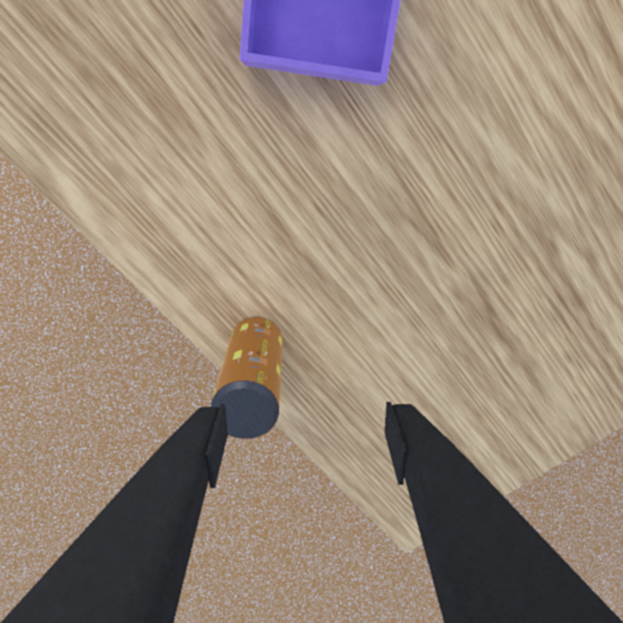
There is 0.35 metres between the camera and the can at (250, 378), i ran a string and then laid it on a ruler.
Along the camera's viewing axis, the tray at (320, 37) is 0.375 metres out.
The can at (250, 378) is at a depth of 0.35 metres.
